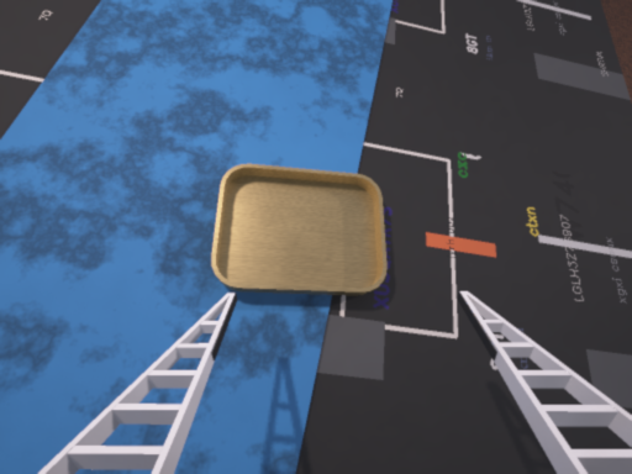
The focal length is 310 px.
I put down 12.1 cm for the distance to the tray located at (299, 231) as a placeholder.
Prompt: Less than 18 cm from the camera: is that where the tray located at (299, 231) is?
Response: no

